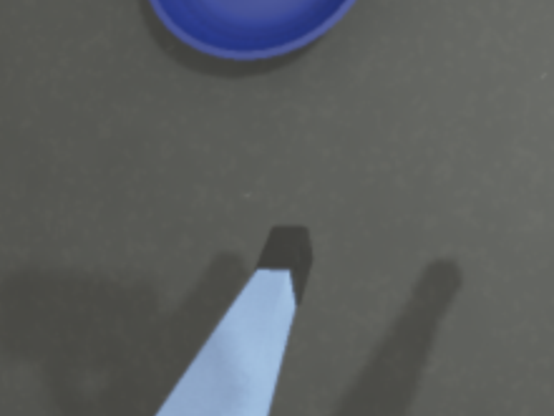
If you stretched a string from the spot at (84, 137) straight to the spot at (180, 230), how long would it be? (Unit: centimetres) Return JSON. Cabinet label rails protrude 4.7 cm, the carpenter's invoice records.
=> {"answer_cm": 6}
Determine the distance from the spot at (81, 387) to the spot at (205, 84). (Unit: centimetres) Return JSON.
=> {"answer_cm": 14.5}
